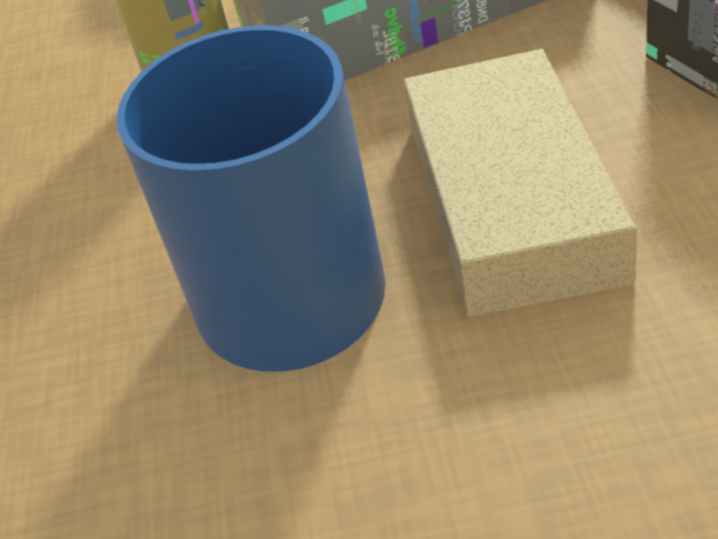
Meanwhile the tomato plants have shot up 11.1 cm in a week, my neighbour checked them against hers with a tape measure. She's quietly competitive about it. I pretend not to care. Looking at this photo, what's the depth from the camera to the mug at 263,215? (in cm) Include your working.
Physical size ~ 8.0 cm
Edge pixels: (162, 238), (360, 159)
Size in pixels = sqrt((360 - 162)**2 + (238 - 159)**2) = 213 px
Focal length ~ 990 px
Distance from the camera = focal length * physical size / size in pixels = 990 * 8.0 / 213 = 37.2 cm
